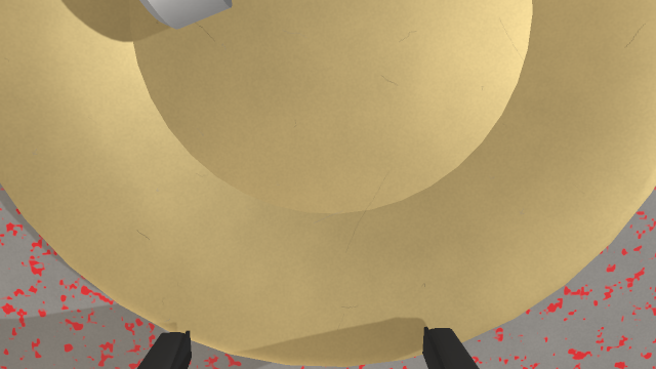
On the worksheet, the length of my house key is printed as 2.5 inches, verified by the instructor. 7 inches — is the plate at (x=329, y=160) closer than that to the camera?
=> Yes
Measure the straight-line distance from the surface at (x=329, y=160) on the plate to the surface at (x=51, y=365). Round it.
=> About 4 inches
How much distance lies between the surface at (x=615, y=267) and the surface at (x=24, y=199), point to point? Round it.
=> About 7 inches
